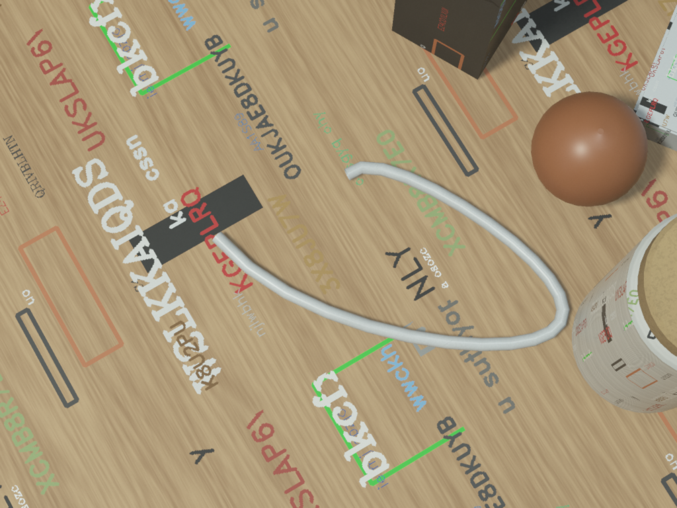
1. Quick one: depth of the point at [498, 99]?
67.9 cm
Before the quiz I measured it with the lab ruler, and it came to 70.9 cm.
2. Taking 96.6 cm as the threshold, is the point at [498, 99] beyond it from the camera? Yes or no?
no
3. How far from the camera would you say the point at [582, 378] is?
67.5 cm
